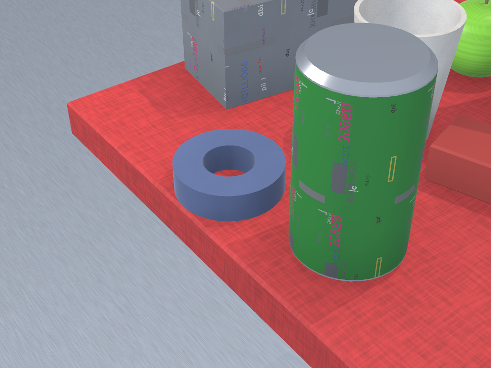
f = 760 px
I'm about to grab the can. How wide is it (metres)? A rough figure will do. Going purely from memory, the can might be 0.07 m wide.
About 0.06 m

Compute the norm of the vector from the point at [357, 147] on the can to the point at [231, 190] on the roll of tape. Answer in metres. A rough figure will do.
About 0.11 m

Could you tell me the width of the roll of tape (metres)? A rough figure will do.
About 0.07 m

